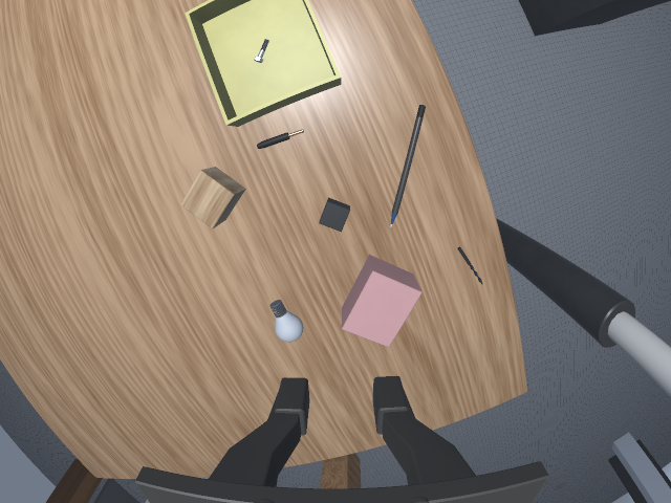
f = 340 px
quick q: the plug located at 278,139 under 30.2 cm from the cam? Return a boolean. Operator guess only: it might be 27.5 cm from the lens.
false
